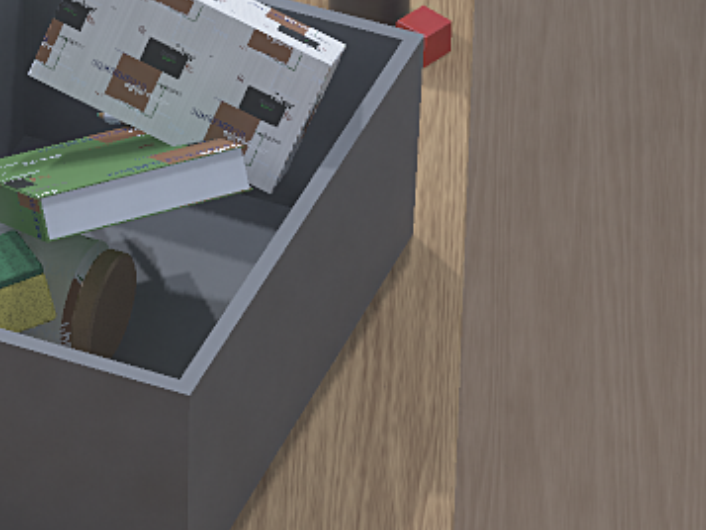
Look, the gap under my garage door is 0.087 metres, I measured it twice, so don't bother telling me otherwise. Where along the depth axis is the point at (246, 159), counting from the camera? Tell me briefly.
Maybe 2.94 metres.
